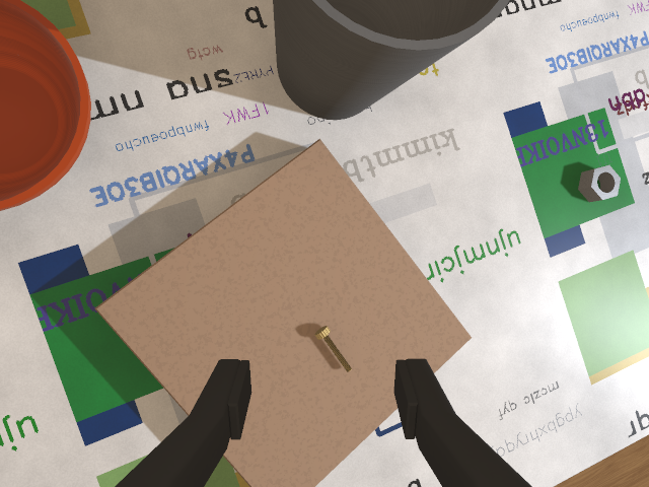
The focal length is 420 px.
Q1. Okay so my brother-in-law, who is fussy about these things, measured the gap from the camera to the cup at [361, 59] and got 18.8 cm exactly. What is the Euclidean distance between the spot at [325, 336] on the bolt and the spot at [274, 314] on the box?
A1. 3.5 cm

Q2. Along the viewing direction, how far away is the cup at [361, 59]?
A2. Based on your figure, 18.8 cm.

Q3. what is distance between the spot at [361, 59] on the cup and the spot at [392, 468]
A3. I get 27.8 cm.

